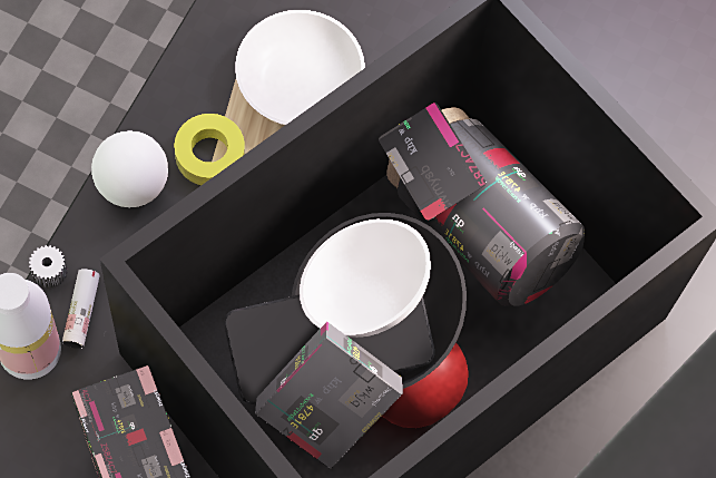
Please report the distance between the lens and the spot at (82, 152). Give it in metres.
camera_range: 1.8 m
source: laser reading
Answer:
1.8 m
